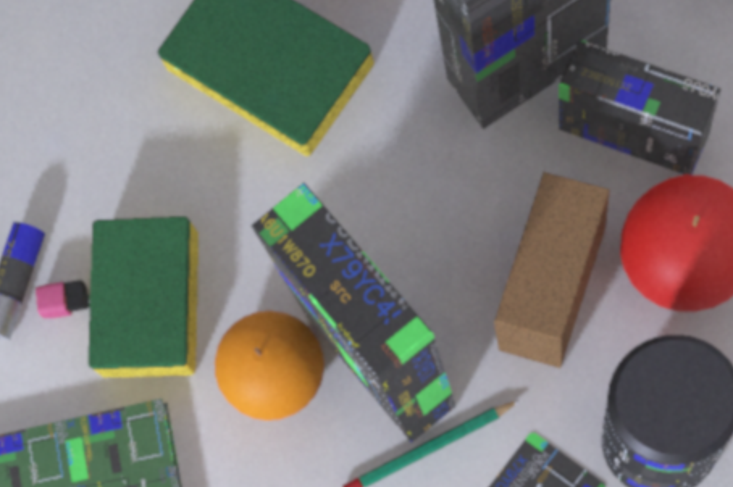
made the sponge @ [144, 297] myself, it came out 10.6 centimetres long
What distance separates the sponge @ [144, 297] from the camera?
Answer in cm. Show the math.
Physical size: about 10.6 cm (your figure)
Endpoints: (141, 377), (144, 219)
Apparent size = sqrt((144 - 141)^2 + (377 - 219)^2) = 158 px
Focal length: about 1550 px
Depth = focal length * physical size / apparent size = 1550 * 10.6 / 158 = 104.0 cm
